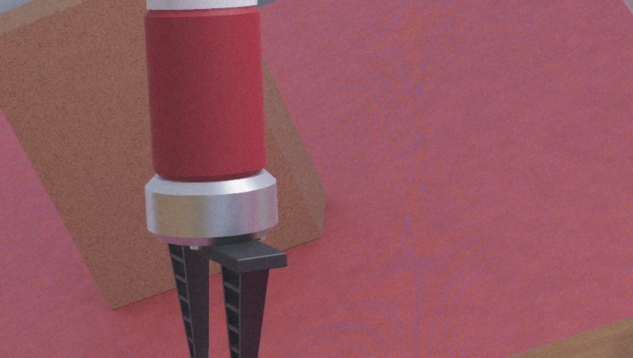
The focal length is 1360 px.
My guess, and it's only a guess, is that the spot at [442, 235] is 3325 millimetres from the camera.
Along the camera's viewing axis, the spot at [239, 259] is 545 millimetres out.
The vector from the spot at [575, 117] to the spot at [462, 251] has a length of 574 millimetres.
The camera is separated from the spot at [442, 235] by 3001 millimetres.
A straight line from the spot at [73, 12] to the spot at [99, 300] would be 801 millimetres long.
